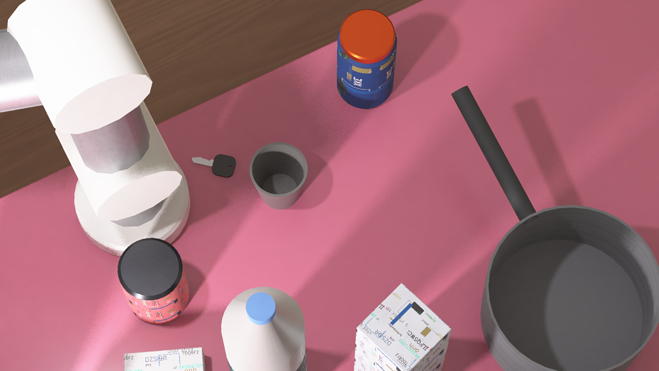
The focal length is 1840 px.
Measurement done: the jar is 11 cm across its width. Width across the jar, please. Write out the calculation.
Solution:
Physical size ~ 11.0 cm (given)
No estimate is needed, so the answer is 11.0 cm.
